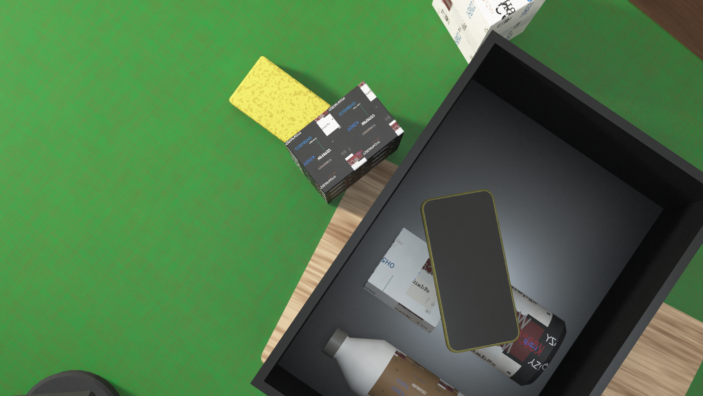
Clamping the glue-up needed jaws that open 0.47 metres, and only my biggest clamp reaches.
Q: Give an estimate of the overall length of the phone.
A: 0.15 metres
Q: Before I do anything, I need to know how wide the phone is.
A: 0.07 metres
